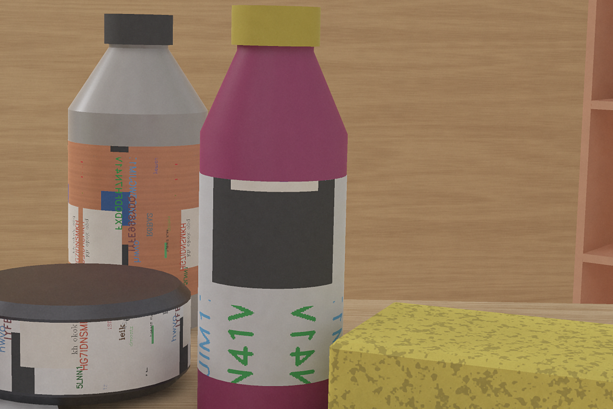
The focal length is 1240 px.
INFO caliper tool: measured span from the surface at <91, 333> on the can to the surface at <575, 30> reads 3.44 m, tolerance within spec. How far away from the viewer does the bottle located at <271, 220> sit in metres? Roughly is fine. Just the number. 0.53
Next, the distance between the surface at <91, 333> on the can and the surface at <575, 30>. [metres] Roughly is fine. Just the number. 3.44
